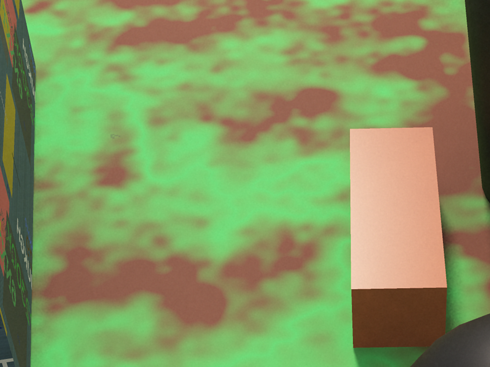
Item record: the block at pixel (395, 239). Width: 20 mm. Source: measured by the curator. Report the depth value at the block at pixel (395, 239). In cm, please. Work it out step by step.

Physical size = 2.0 cm (from the question)
Edge pixels: (350, 238), (441, 236)
Apparent size = √((441 − 350)² + (238 − 236)²) = 91 px
Focal length ≈ 1280 px
Depth = focal length × physical size / apparent size = 1280 × 2.0 / 91 = 28.1 cm
